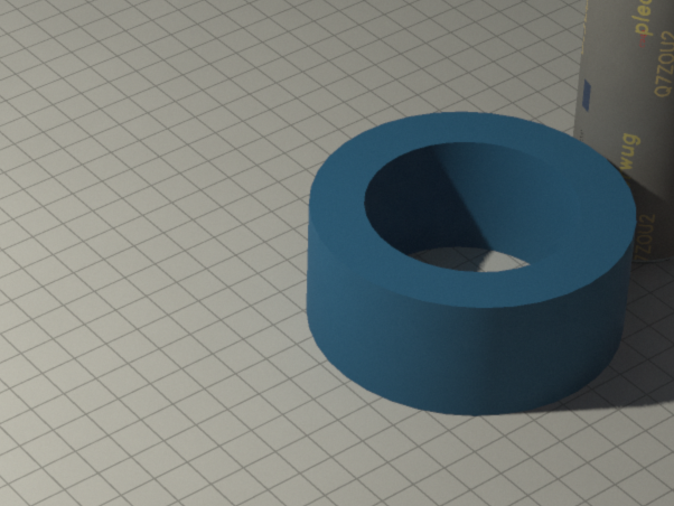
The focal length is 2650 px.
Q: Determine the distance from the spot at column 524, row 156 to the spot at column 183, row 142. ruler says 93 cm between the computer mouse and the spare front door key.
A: about 15 cm
